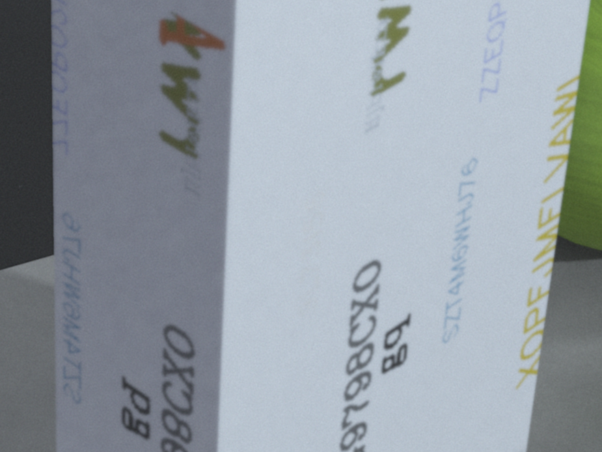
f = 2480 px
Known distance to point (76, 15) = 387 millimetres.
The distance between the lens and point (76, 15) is 387 millimetres.
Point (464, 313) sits 454 millimetres from the camera.
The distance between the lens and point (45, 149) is 1698 millimetres.
